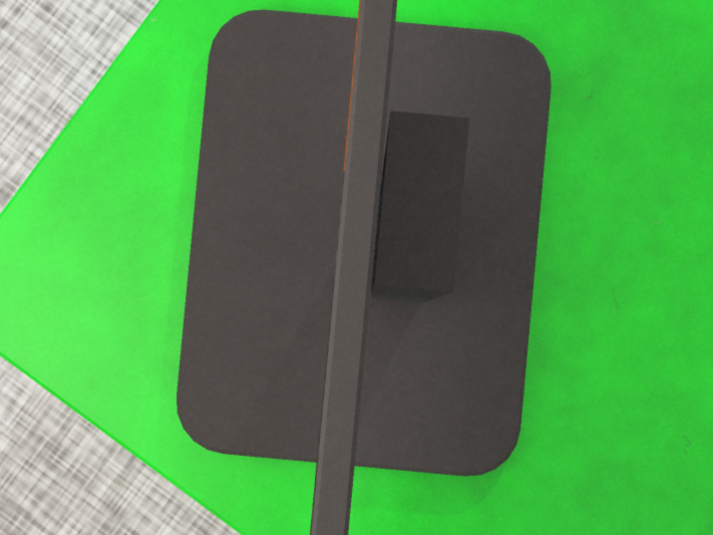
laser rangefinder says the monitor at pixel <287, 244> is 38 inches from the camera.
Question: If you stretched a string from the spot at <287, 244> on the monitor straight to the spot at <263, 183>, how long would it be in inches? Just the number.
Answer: 1.6

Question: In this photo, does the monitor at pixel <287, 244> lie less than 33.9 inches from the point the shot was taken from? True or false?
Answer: false

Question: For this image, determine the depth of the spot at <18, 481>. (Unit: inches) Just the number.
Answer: 69.7

